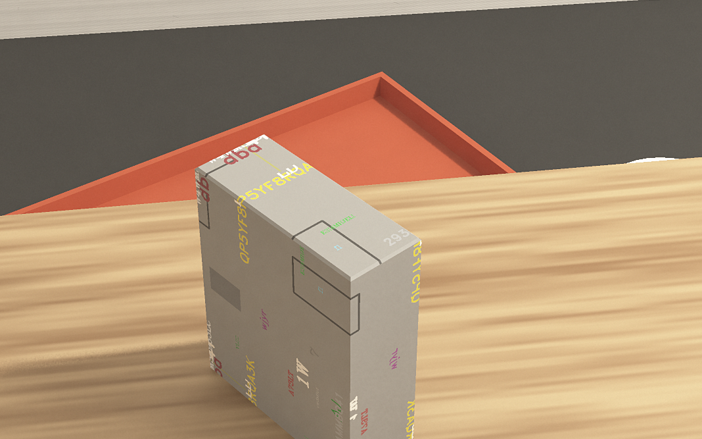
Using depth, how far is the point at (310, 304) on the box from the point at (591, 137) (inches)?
25.4 in
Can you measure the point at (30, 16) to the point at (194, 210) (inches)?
24.2 in
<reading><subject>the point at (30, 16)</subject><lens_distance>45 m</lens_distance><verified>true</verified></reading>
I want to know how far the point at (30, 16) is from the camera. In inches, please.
It looks closer to 45.1 in, so I'd double-check that 45 m.
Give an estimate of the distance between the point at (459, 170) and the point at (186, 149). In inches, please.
7.5 in
